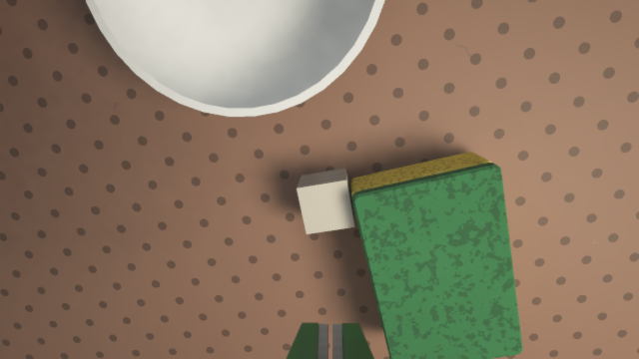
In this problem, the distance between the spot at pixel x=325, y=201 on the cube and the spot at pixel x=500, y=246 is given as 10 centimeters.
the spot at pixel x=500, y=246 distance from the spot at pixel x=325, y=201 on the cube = 10 centimeters
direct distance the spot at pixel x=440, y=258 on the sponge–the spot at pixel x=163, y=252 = 19 centimeters
